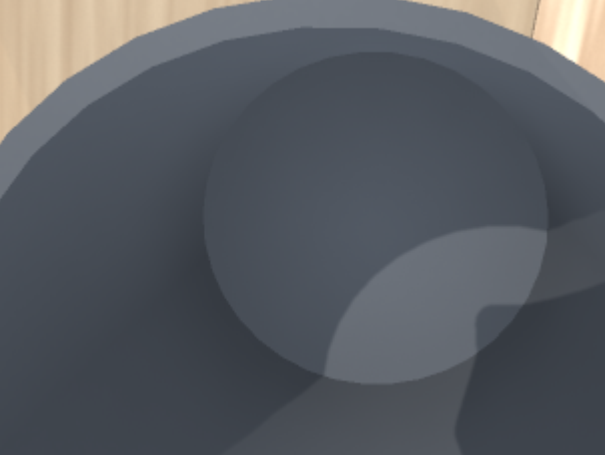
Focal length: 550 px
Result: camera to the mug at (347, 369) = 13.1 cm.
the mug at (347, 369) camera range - 13.1 cm.
